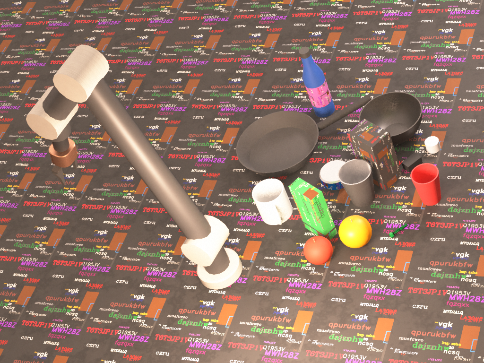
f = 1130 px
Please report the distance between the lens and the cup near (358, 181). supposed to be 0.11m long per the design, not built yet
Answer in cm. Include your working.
Actual size: about 12.4 cm
Endpoints: (349, 160), (370, 203)
Size in the image = sqrt((370 - 349)^2 + (203 - 160)^2) = 48 px
Depth = focal length * actual size / size in the image = 1130 * 12.4 / 48 = 291.9 cm
